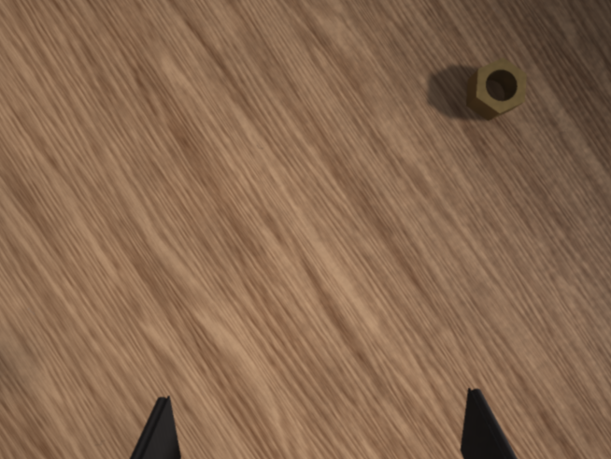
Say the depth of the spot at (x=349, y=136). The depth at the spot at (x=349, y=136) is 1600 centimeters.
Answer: That 1600 centimeters doesn't fit this picture. I'd estimate 22.9 centimeters.
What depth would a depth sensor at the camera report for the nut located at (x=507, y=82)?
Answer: Somewhere near 22.6 centimeters.
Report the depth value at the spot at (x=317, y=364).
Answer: 22.3 centimeters.
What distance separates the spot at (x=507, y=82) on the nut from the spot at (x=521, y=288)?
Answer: Around 11.1 centimeters.
